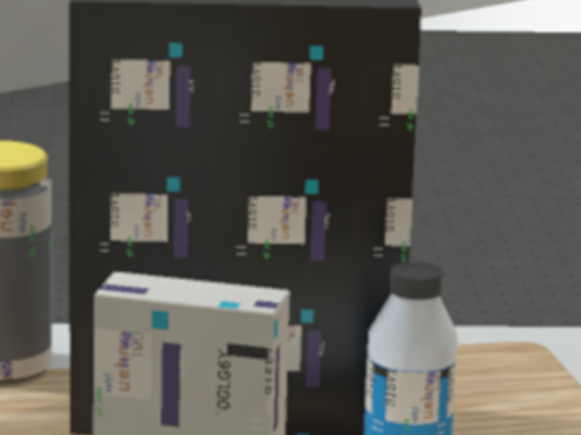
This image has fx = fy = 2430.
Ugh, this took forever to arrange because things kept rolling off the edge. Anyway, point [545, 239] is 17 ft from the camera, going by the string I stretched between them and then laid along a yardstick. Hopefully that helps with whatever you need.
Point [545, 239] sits 17 ft from the camera.
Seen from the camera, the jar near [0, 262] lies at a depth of 6 ft.
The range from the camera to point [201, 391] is 5 ft.
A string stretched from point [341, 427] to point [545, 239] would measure 11 ft.
